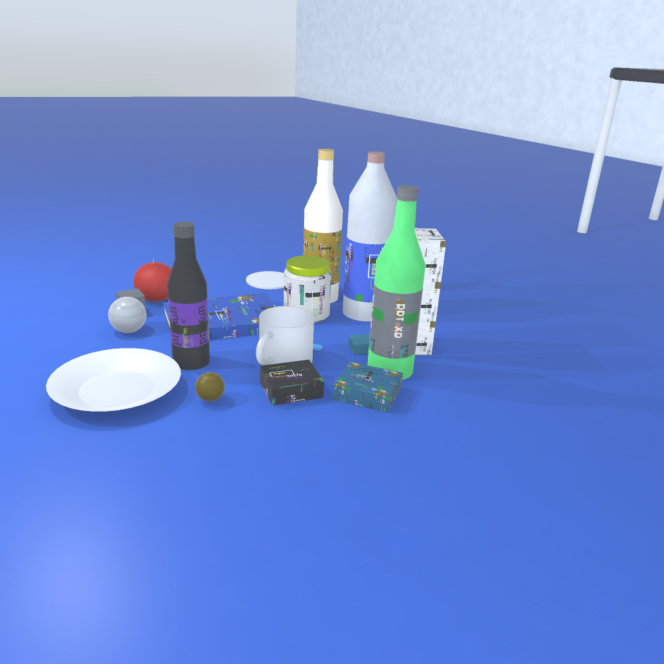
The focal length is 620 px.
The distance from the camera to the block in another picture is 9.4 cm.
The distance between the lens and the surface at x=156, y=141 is 303.5 cm.
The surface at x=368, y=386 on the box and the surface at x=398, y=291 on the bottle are 14.9 cm apart.
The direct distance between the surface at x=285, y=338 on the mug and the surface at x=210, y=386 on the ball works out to 15.1 cm.
